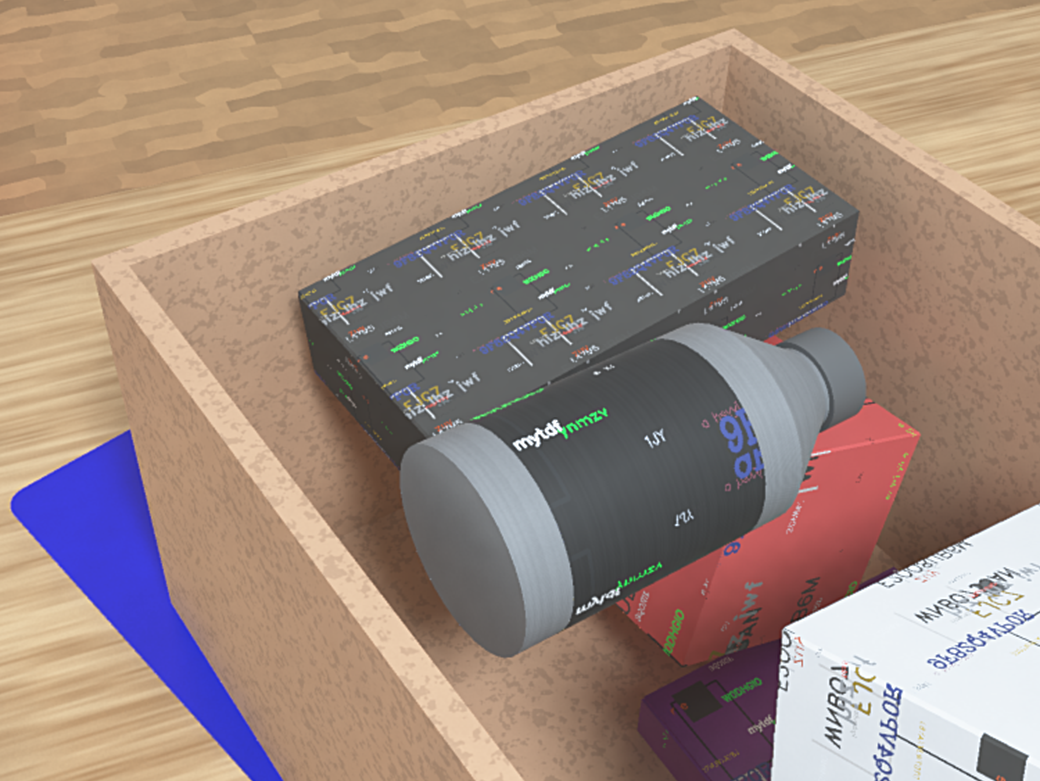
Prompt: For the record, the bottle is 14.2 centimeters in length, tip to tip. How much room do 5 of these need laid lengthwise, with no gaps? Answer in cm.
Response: 71 centimeters

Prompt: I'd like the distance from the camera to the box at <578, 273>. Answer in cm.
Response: 47 centimeters

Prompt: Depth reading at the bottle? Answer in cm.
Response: 37.5 centimeters

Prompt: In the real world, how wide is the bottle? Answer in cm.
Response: 6 centimeters

